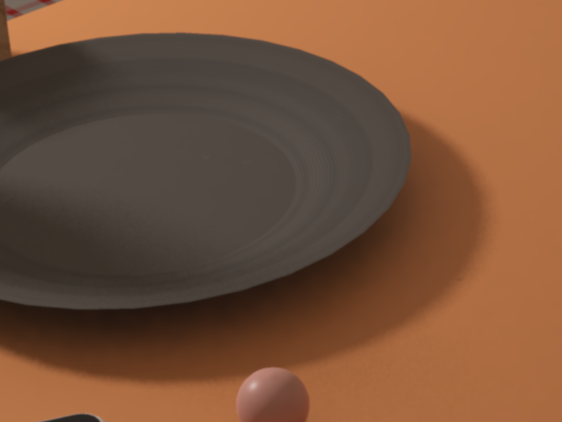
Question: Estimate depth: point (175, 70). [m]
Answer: 0.826 m

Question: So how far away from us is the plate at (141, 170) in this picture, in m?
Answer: 0.764 m

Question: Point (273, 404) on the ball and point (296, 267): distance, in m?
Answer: 0.084 m

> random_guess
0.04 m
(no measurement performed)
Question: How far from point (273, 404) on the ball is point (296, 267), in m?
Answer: 0.084 m

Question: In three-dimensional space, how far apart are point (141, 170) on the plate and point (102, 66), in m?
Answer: 0.086 m

